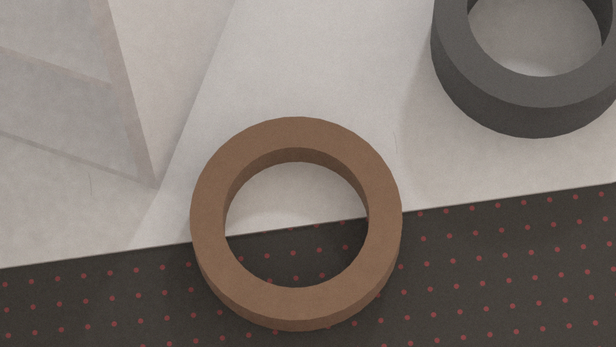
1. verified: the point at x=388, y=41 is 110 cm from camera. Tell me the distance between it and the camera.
That's 110 cm.
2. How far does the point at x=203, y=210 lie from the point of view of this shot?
Depth: 104.6 cm.
